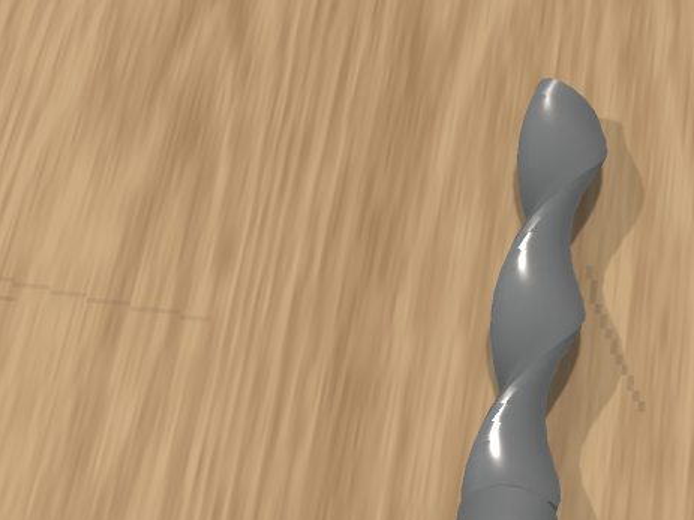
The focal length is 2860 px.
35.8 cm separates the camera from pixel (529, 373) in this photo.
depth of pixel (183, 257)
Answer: The camera is 39.1 cm from pixel (183, 257).
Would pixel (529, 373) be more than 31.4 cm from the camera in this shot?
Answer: Yes.
